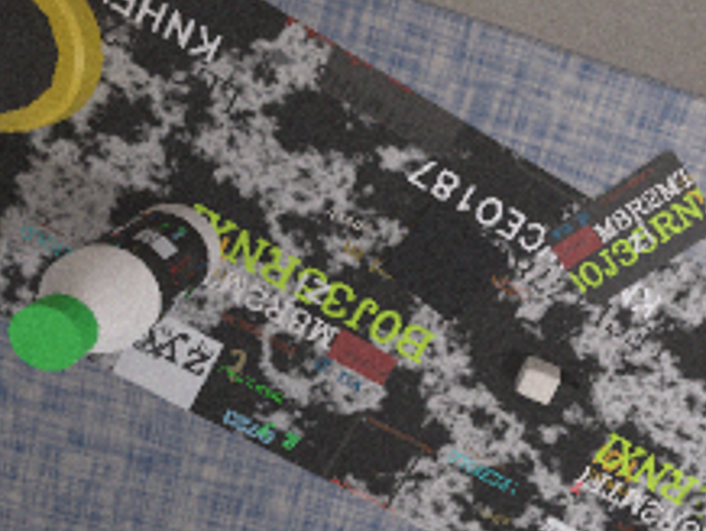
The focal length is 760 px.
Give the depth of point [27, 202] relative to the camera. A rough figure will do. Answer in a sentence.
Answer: In camera coordinates, point [27, 202] has a depth of 47 cm.
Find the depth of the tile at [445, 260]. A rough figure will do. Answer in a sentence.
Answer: The distance between the lens and the tile at [445, 260] is 42 cm.
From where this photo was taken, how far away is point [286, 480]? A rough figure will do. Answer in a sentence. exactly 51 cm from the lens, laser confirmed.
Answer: The distance between the lens and point [286, 480] is 51 cm.
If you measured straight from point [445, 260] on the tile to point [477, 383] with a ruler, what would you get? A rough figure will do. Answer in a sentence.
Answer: The direct distance between point [445, 260] on the tile and point [477, 383] works out to 8 cm.
